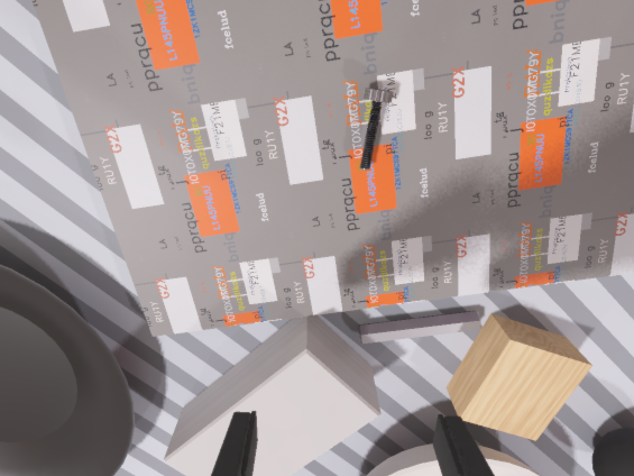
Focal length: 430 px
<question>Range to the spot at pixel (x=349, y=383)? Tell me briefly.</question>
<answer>I'd estimate 17.2cm.</answer>
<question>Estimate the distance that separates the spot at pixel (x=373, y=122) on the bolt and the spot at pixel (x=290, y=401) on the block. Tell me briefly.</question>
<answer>11.3cm</answer>
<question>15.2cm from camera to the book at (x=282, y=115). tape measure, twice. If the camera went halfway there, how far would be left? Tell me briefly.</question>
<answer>That comes to 7.6cm.</answer>
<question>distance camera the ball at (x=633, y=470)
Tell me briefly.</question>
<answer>It's 19.4cm away.</answer>
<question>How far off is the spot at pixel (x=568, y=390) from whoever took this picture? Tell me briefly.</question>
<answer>The camera is 18.7cm from the spot at pixel (x=568, y=390).</answer>
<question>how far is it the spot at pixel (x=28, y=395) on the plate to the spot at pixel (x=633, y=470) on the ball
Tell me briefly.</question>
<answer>28.7cm</answer>
